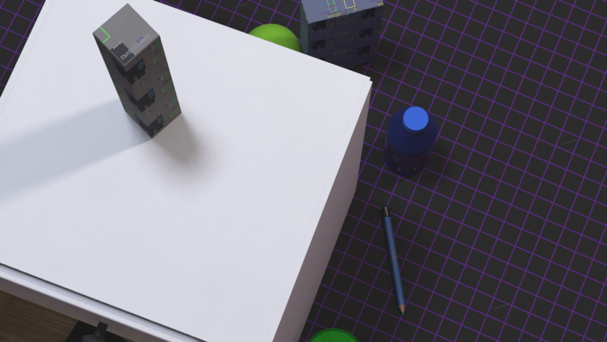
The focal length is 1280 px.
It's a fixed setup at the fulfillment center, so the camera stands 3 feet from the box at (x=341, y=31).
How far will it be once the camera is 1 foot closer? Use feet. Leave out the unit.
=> 2
